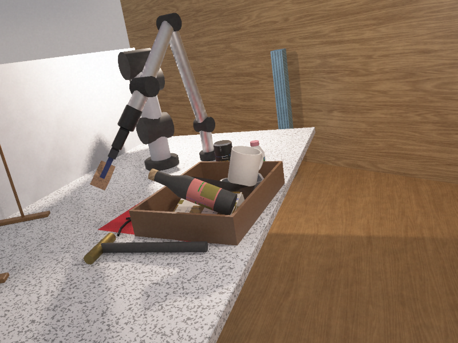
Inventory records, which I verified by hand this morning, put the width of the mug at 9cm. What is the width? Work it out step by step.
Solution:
True span ≈ 9.0 cm, as given
No estimate is needed, so the answer is 9.0 cm.
